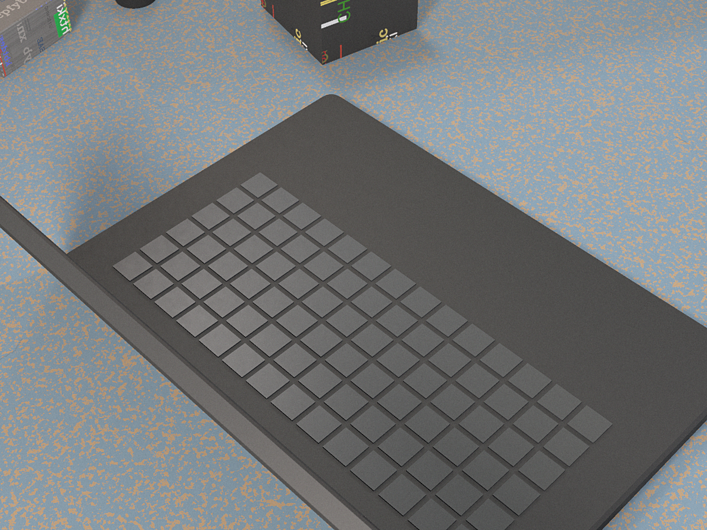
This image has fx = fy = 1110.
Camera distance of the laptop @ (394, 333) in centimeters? 59.2 cm
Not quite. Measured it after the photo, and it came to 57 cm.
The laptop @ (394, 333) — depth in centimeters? 57 cm
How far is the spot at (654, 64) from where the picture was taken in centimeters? 74.5 cm
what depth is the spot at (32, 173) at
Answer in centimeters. 67.3 cm
